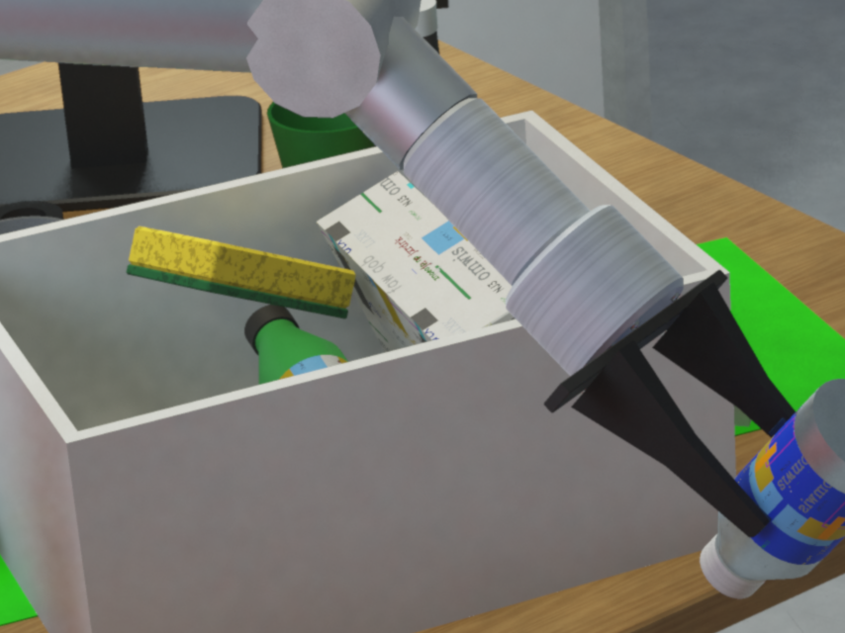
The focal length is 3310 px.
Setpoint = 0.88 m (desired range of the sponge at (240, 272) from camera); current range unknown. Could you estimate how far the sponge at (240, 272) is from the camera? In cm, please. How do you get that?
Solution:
Actual span ≈ 2.8 cm
Opposite edges: (236, 296), (246, 248)
Span in pixels = √((246 - 236)² + (296 - 248)²) = 49 px
Depth = focal length · actual span / span in pixels = 3310 · 2.8 / 49 = 189.1 cm
